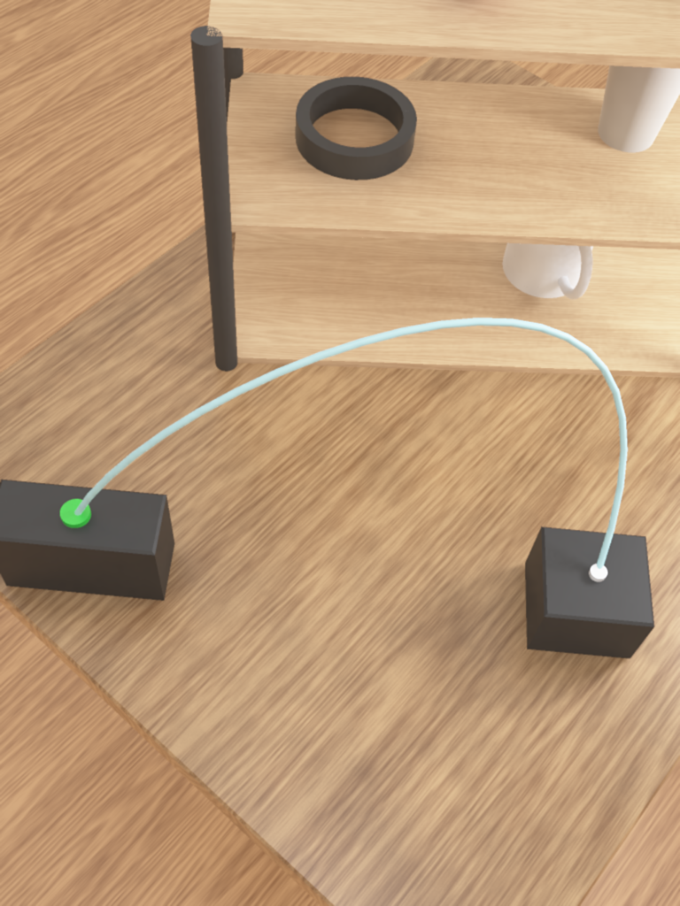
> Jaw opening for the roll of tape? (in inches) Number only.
3.8
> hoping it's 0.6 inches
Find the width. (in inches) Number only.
3.8
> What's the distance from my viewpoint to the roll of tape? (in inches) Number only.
31.8
